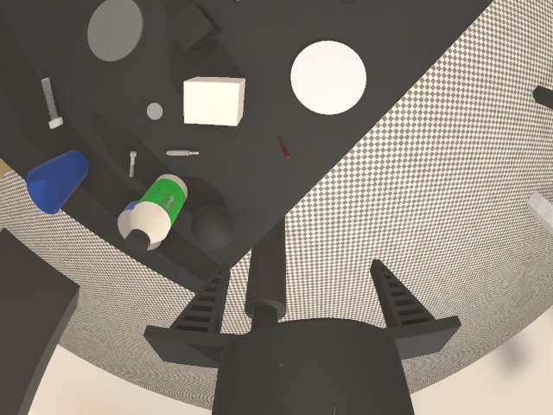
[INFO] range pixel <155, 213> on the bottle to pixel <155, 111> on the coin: 0.141 m
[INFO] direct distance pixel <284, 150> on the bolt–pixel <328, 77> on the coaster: 0.112 m
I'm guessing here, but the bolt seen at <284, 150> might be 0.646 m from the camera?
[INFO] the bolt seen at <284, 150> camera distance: 0.346 m
